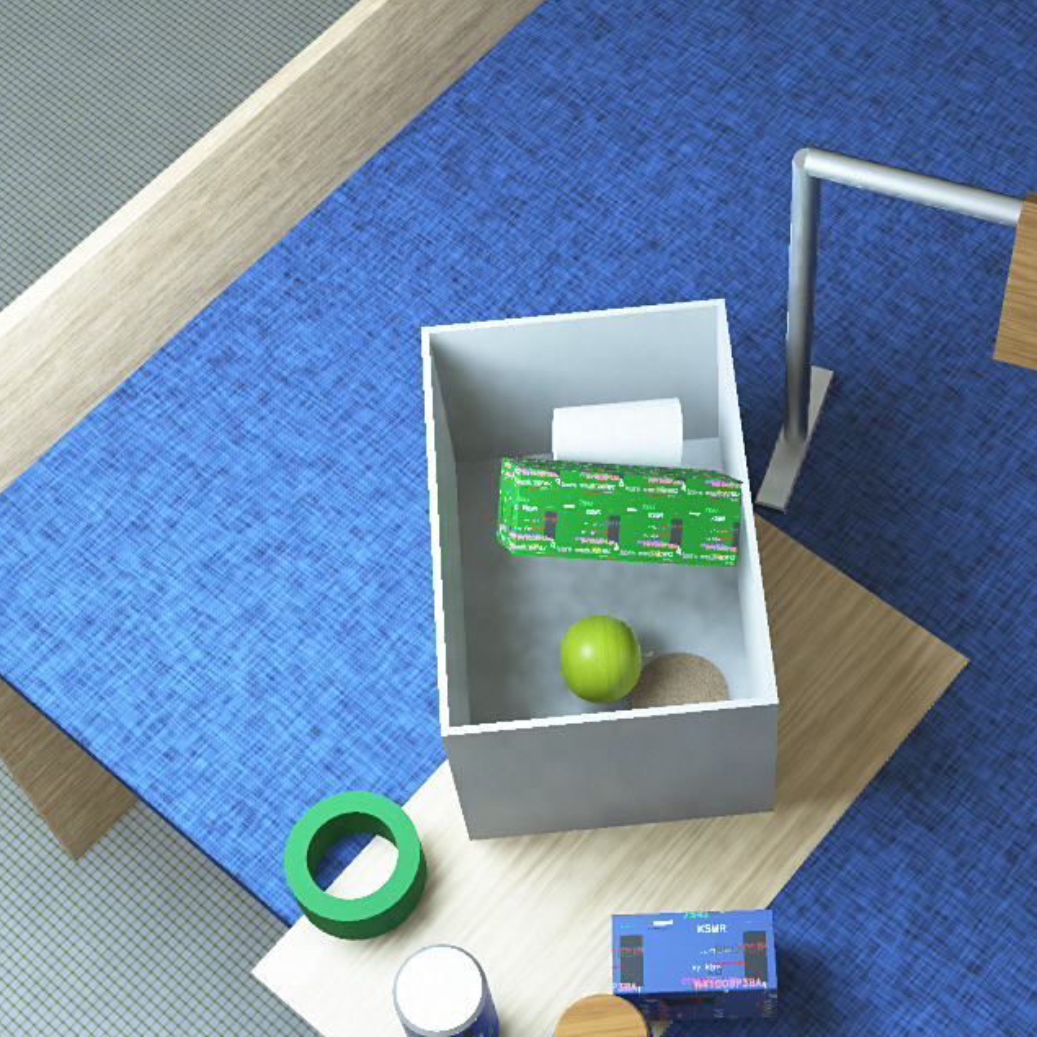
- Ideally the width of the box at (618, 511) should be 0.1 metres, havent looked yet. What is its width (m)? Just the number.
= 0.08
